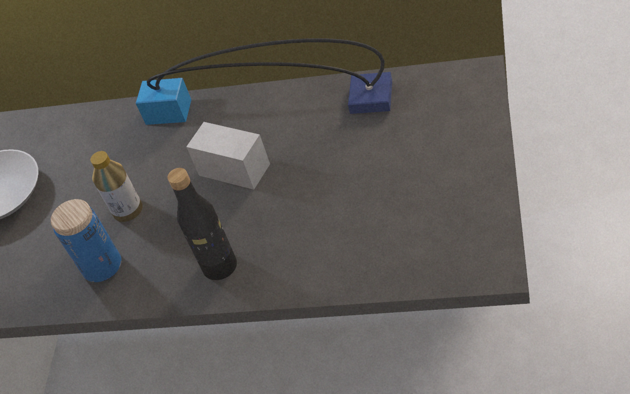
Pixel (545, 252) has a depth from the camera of 2.5 meters.
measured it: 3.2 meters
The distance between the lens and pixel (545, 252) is 3.2 meters.
